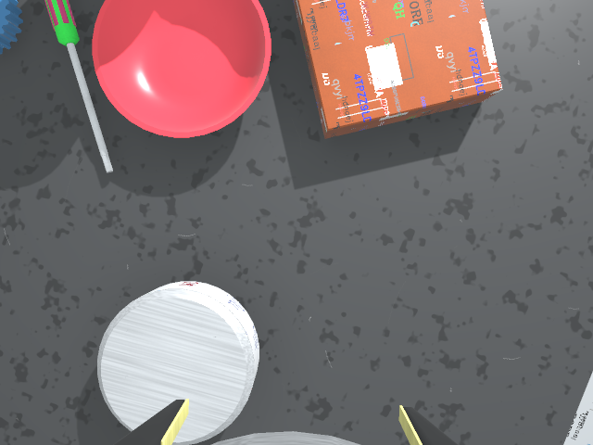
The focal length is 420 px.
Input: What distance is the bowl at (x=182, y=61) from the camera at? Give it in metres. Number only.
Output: 0.252
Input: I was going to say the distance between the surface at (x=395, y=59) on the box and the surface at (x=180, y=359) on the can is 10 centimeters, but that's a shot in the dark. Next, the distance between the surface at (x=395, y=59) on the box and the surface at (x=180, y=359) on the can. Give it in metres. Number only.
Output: 0.196
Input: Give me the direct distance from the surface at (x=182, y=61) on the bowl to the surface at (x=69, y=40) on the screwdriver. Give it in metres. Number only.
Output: 0.065
